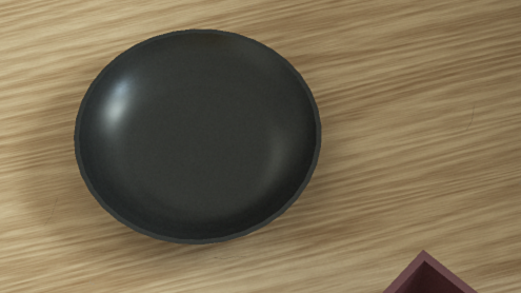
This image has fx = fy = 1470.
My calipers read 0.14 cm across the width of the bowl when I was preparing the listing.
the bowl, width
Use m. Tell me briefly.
It looks closer to 0.14m, so I'd double-check that 0.14 cm.
